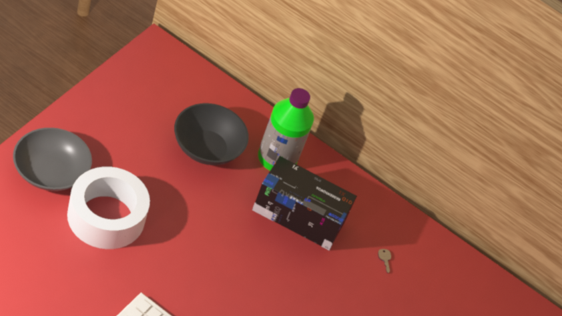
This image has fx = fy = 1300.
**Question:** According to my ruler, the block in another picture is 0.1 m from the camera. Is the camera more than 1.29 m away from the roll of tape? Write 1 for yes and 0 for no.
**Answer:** 1

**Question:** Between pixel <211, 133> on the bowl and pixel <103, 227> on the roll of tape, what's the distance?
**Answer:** 0.29 m

